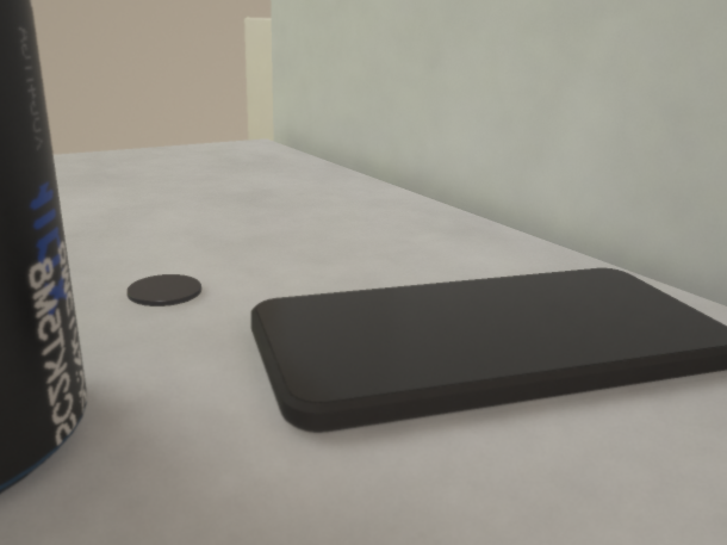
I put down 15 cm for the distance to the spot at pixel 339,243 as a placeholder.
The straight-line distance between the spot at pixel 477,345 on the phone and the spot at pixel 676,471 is 5.9 cm.
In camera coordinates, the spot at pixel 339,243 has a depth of 29.2 cm.
